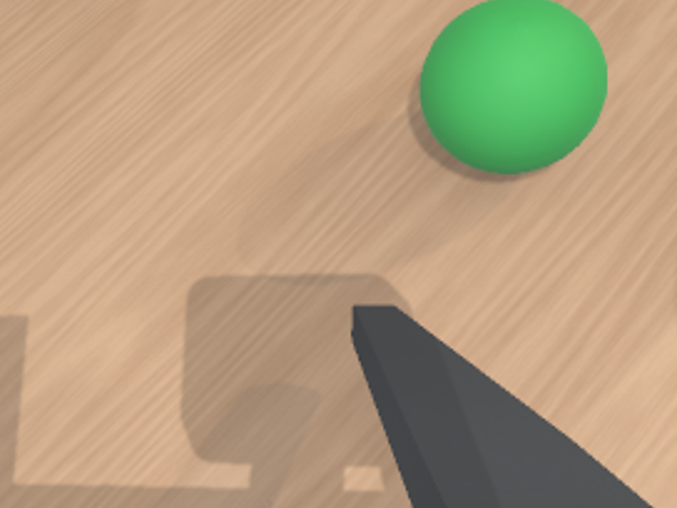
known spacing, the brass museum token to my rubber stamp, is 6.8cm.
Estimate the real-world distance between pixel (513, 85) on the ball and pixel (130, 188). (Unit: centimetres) roughly 8.7cm
